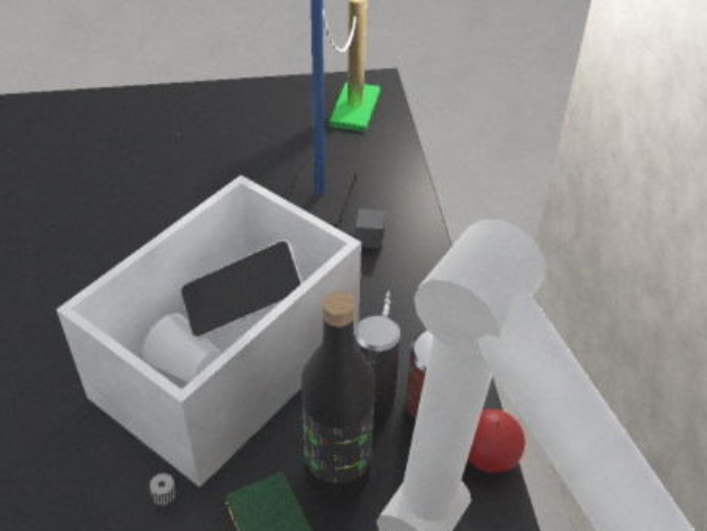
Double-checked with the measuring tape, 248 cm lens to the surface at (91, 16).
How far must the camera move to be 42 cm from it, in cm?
206 cm
